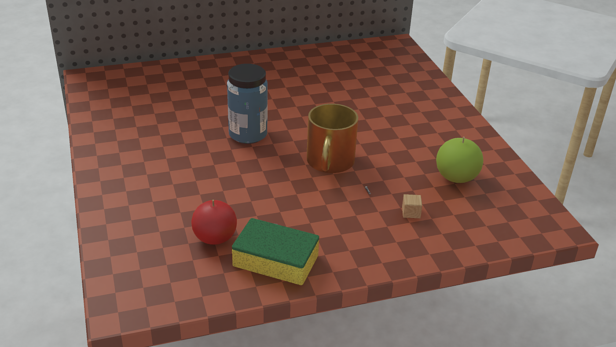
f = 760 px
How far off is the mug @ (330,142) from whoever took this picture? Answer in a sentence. The mug @ (330,142) has a depth from the camera of 1.172 m.
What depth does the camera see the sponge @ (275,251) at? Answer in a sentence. Relative to the camera, the sponge @ (275,251) sits at a depth of 1.012 m.
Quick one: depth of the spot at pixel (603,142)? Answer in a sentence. The spot at pixel (603,142) has a depth from the camera of 2.515 m.
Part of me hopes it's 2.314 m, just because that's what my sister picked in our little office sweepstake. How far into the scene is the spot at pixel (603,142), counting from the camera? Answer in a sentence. Relative to the camera, the spot at pixel (603,142) sits at a depth of 2.515 m.
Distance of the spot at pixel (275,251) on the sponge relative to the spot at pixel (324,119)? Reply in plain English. Straight-line distance, the spot at pixel (275,251) on the sponge to the spot at pixel (324,119): 0.313 m.
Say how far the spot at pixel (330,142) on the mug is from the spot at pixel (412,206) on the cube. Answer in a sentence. The 3D distance between the spot at pixel (330,142) on the mug and the spot at pixel (412,206) on the cube comes to 0.16 m.
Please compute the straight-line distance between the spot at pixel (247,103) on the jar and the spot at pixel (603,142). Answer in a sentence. Measured in 3D, the distance from the spot at pixel (247,103) on the jar to the spot at pixel (603,142) is 1.675 m.
